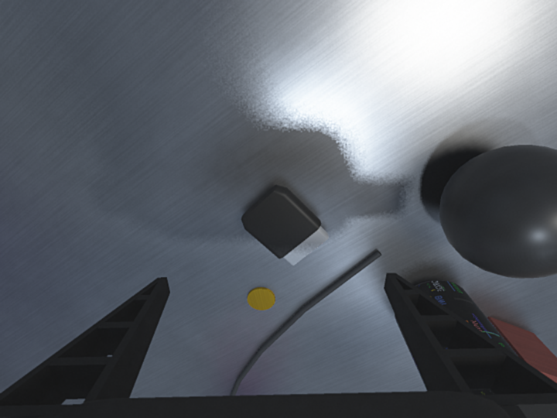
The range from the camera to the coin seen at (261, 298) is 21.9 cm.
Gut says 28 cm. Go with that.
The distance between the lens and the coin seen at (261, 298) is 21.9 cm.
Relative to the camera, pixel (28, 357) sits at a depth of 25.4 cm.
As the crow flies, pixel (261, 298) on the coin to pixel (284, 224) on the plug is 6.9 cm.
